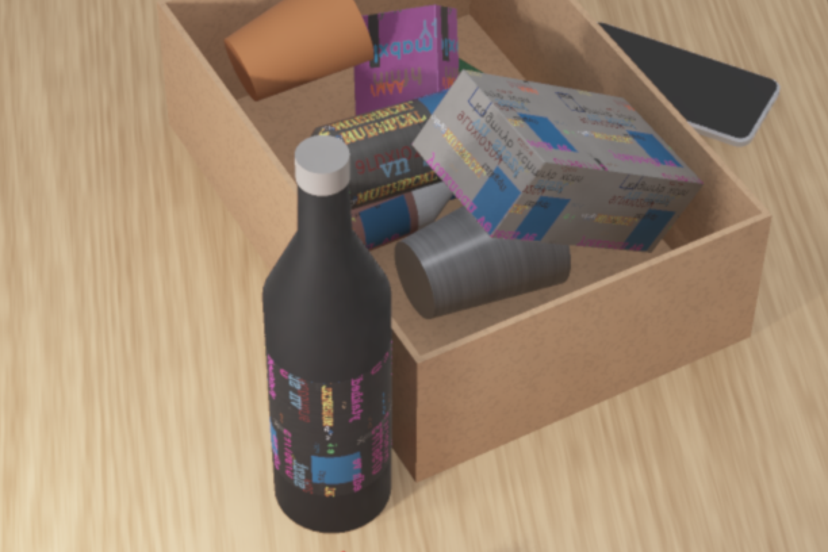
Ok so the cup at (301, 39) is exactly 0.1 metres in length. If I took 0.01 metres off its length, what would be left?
0.09 metres

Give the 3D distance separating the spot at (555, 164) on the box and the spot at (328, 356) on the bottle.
roughly 0.21 metres

